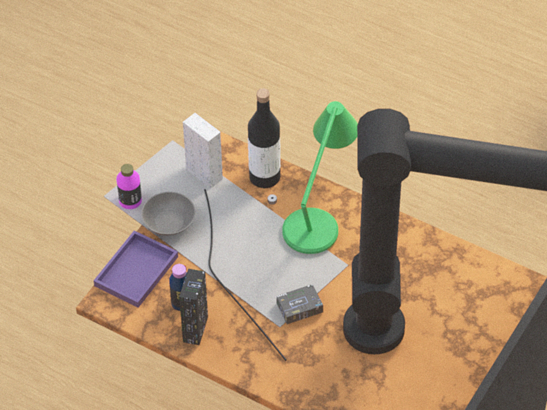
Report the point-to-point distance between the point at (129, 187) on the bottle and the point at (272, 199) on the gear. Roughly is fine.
34cm.
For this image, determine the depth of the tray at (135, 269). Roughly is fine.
459cm.
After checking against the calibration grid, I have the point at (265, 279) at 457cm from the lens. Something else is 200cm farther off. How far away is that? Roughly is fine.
657cm.
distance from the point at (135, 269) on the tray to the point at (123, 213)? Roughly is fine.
108cm.
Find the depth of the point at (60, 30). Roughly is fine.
611cm.
